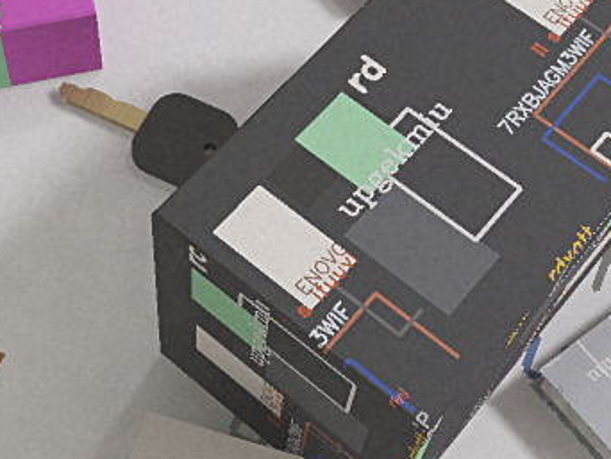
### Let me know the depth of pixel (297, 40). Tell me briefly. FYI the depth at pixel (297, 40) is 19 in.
No need to estimate: it's 19 in.

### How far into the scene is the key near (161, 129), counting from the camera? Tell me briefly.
18 in from the camera.

